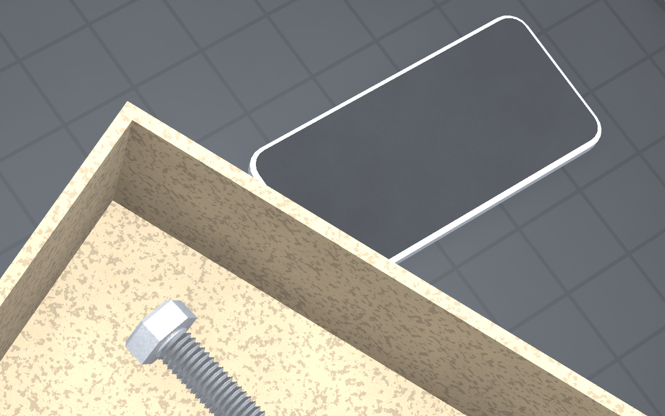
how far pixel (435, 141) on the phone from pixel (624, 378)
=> About 4.8 inches
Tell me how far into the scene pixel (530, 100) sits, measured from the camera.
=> About 34.7 inches
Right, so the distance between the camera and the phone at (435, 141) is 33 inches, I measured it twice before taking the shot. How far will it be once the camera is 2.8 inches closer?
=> 30.2 inches
